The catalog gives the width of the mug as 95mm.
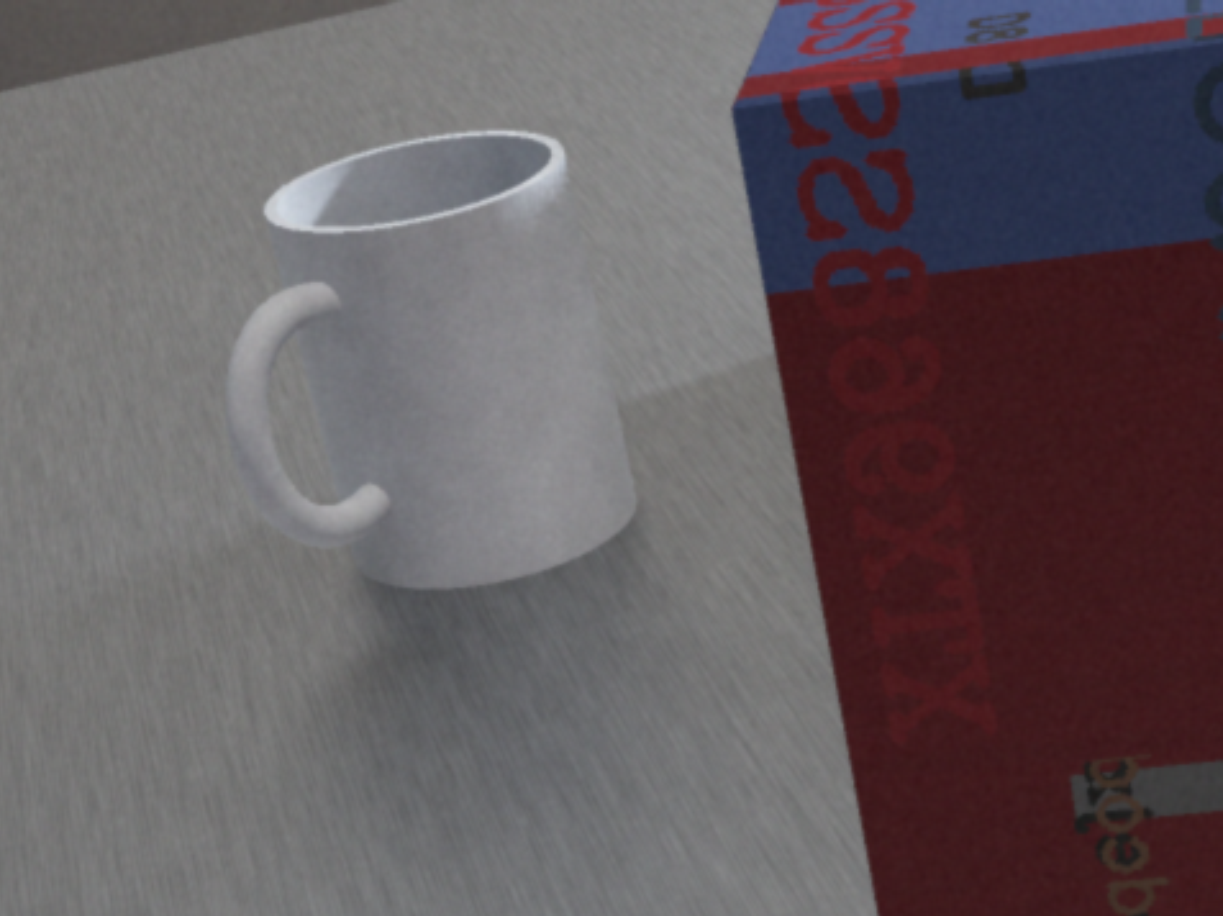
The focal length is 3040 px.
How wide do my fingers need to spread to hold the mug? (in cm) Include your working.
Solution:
True size ≈ 9.5 cm (given)
There's nothing to calculate: the width is 9.5 cm.
